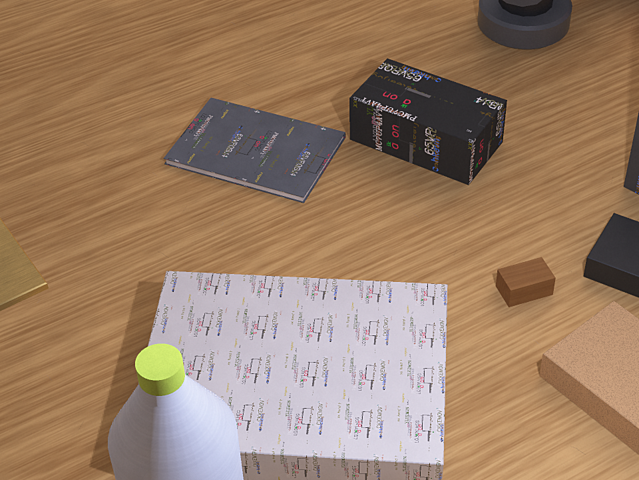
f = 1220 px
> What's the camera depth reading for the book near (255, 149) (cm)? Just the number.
137.7
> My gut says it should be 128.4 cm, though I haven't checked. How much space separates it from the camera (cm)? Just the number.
137.7
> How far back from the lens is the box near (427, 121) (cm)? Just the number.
132.2
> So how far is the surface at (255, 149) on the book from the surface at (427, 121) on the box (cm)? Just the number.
19.9
